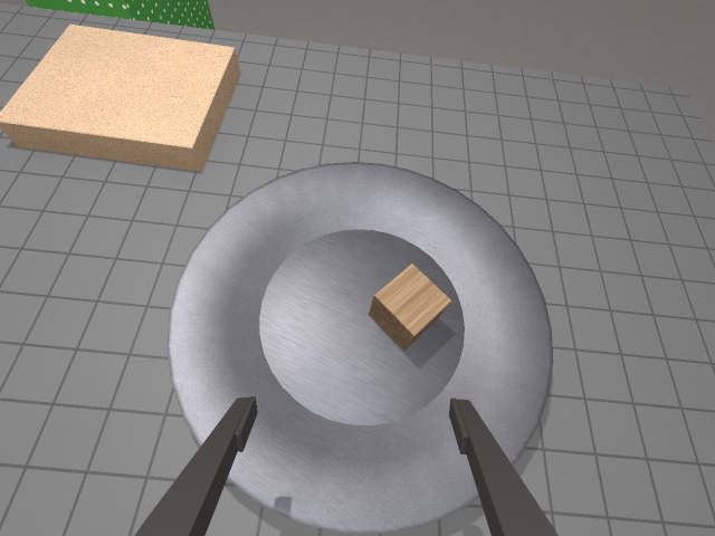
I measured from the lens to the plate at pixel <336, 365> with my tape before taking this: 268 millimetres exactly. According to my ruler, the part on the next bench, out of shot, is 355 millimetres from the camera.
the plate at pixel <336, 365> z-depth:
268 millimetres
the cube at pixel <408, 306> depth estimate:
252 millimetres
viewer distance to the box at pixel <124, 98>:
335 millimetres
